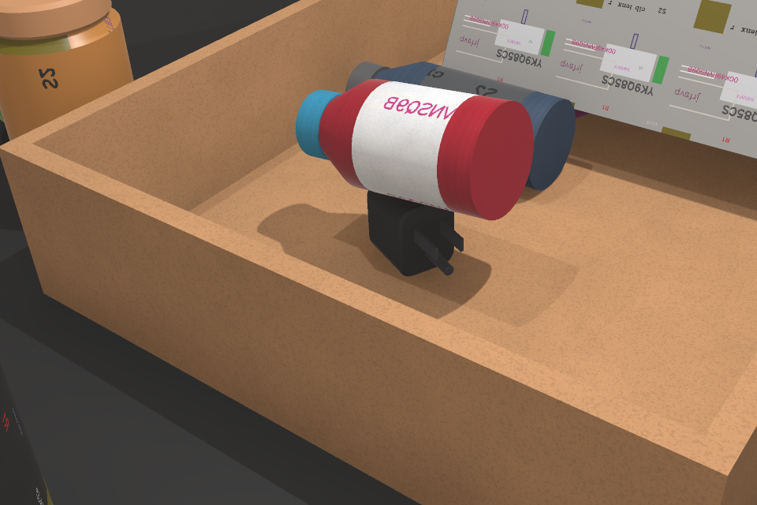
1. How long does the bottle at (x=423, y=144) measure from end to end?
~10.3 cm.
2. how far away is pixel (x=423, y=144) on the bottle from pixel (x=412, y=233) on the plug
~5.4 cm.
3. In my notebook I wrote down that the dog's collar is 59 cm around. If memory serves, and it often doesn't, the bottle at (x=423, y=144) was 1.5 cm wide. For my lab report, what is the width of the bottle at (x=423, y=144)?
~4.6 cm.
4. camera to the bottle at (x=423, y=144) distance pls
~36.3 cm.
